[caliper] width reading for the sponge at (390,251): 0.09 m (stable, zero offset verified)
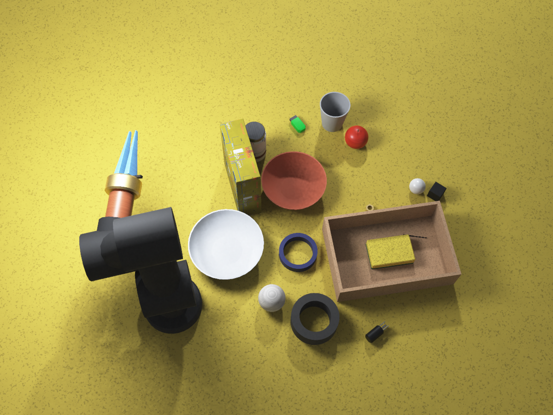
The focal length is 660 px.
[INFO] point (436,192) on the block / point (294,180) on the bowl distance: 0.44 m.
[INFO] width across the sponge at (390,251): 0.09 m.
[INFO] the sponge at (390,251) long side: 0.13 m.
